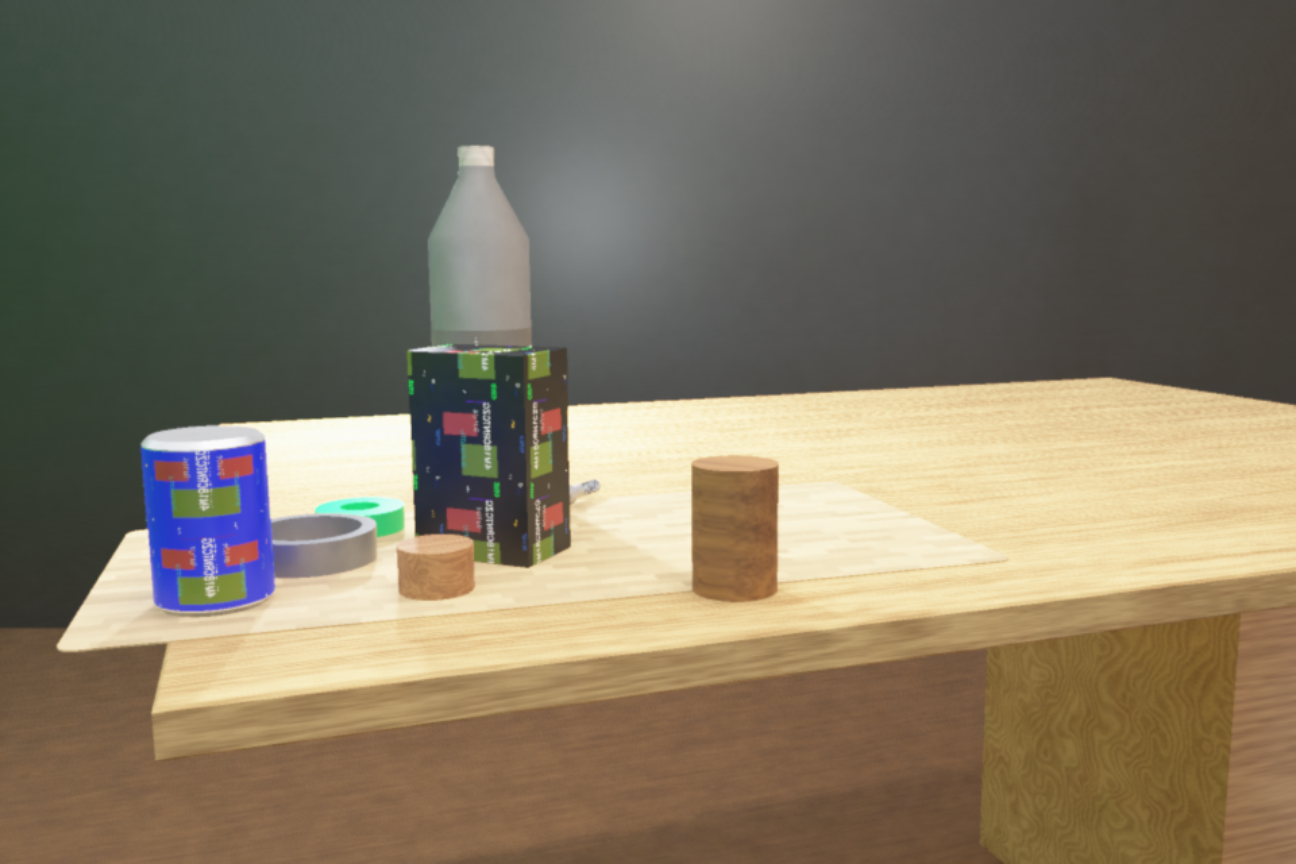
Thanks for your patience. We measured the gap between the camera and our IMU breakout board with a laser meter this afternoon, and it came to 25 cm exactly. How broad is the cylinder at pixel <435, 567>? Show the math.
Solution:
Depth: about 74.7 cm
Edge pixels: (397, 567), (473, 567)
Size in pixels = 473 - 397 = 76 px
Focal length: about 1150 px
True size = depth * size in pixels / focal length = 74.7 * 76 / 1150 = 4.9 cm
